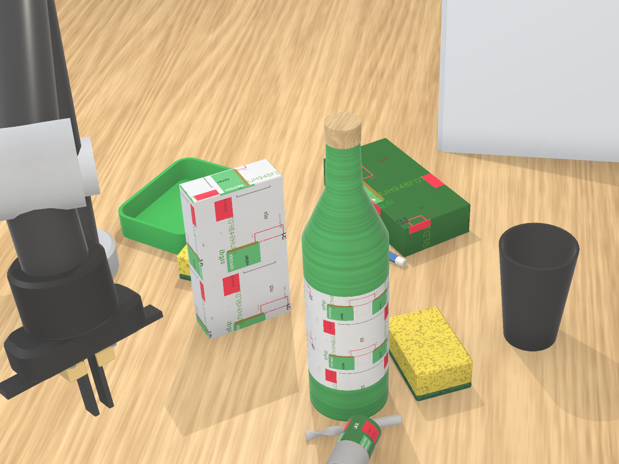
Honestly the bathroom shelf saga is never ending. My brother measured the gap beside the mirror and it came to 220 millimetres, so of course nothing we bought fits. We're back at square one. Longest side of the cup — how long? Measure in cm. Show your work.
Distance ≈ 110.9 cm
Edge pixels: (539, 223), (539, 350)
Apparent span = 350 - 223 = 127 px
Focal length ≈ 1110 px
Real span = distance · apparent span / focal length = 110.9 · 127 / 1110 = 12.7 cm
